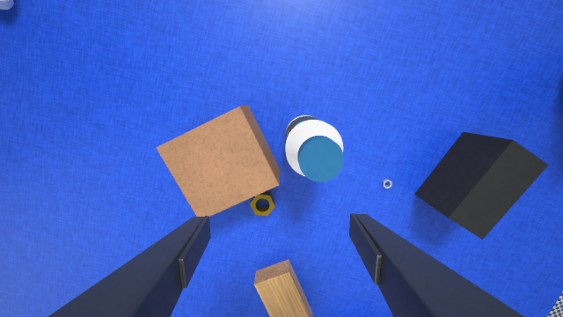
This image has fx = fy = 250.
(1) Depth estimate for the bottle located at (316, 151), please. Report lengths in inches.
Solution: I'd estimate 6 inches.
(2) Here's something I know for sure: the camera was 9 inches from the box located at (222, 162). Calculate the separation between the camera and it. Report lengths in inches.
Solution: From what you told me, 9 inches.
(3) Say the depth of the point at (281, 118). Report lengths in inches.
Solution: 11 inches.
